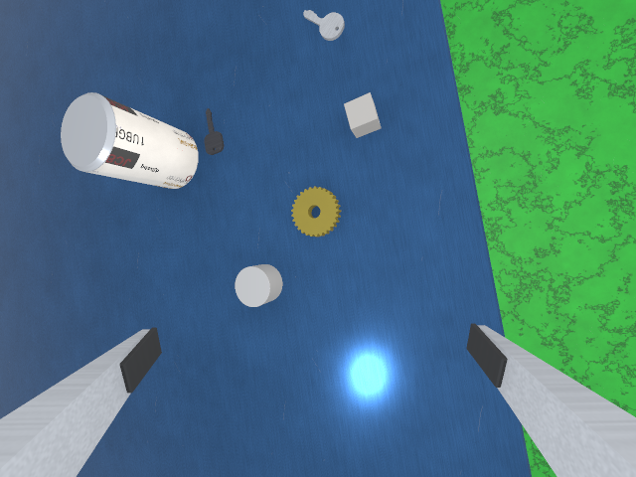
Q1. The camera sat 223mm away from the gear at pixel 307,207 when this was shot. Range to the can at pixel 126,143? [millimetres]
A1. 203

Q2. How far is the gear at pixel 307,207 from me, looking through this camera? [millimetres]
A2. 223

